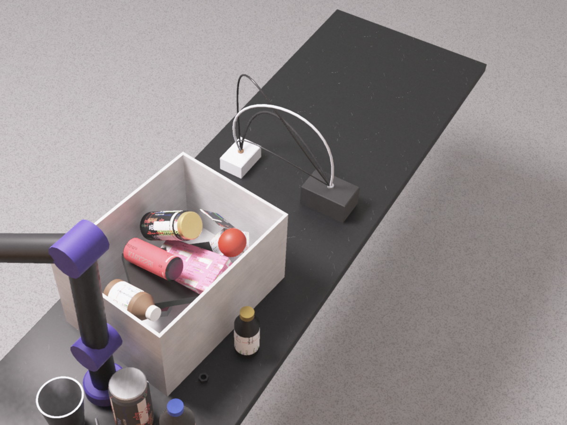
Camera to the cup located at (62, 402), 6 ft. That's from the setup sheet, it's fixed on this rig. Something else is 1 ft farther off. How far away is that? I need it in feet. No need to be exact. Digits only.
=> 7
